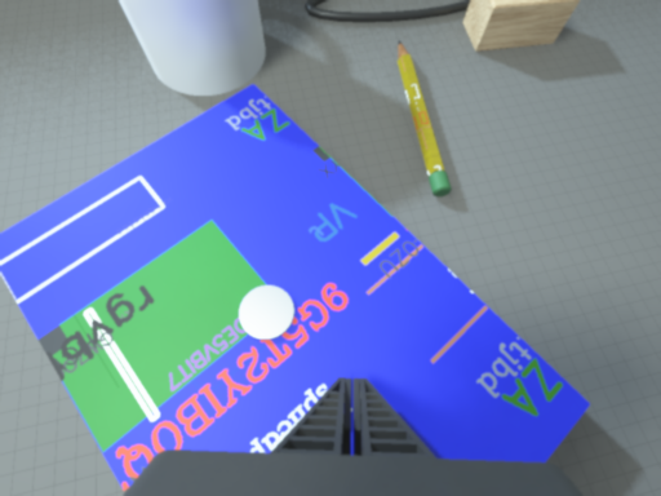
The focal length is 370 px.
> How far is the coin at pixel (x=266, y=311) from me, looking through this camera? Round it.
16 cm
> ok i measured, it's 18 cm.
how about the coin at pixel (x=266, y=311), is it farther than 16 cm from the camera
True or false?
true
